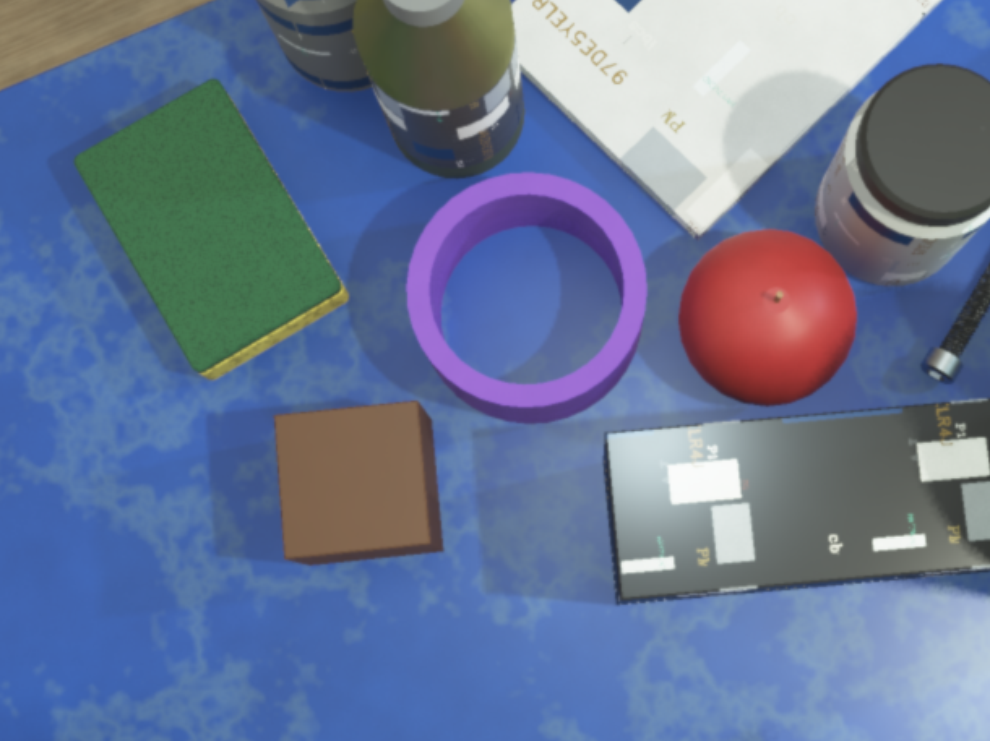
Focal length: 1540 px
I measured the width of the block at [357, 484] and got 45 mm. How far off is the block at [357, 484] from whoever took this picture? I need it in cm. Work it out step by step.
True span = 4.5 cm, as given
Endpoints: (279, 491), (436, 475)
Span in pixels = sqrt((436 - 279)^2 + (491 - 475)^2) = 158 px
Depth = focal length * true span / span in pixels = 1540 * 4.5 / 158 = 43.9 cm
